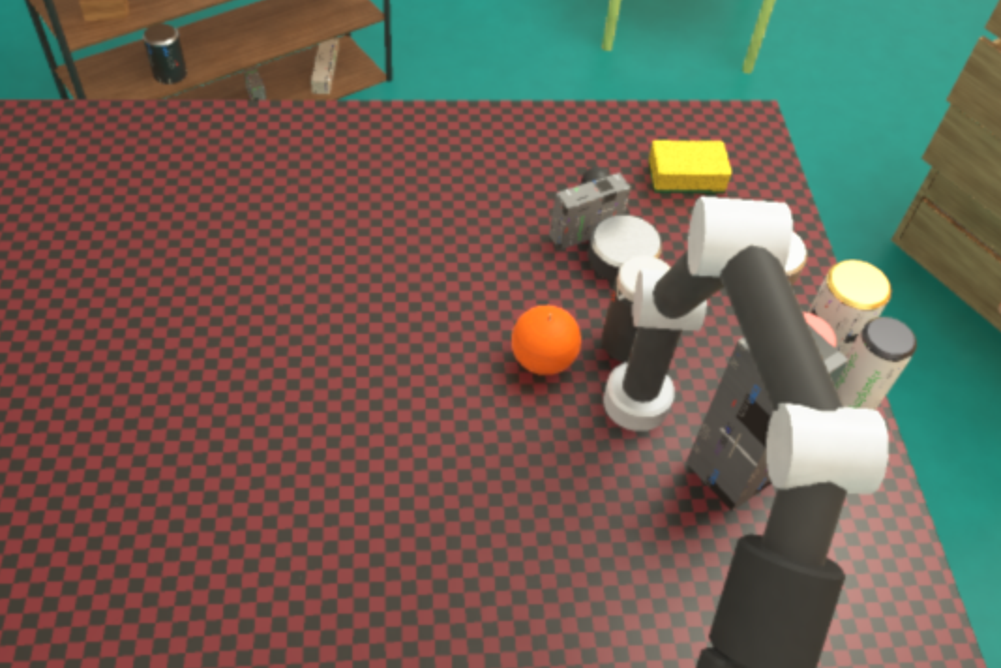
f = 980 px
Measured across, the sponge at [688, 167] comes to 6.7 cm.
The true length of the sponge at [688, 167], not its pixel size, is 9.9 cm.
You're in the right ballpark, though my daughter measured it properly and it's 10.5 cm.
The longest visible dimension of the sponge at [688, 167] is 10.5 cm.
